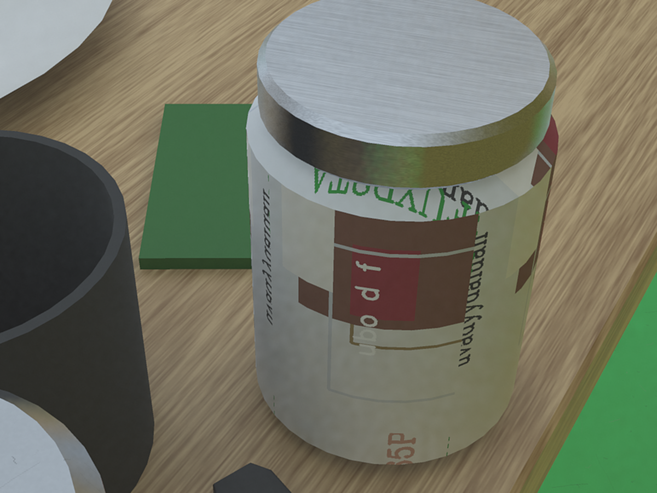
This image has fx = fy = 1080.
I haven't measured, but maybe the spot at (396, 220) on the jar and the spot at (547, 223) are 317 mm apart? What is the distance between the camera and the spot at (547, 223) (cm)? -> It's roughly 38.7 cm from the lens.
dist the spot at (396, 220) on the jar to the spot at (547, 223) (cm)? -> 16 cm or so.
